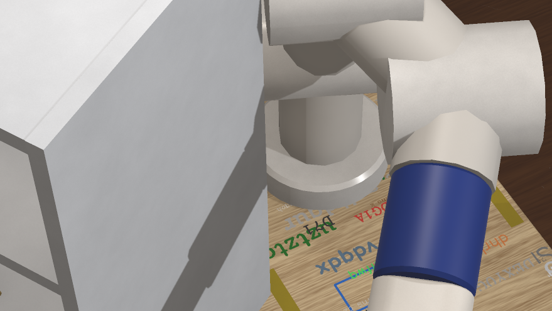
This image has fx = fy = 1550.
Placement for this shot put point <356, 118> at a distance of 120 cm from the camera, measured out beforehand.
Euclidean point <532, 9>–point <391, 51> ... 146 cm
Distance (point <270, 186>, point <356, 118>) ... 9 cm
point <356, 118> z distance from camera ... 120 cm
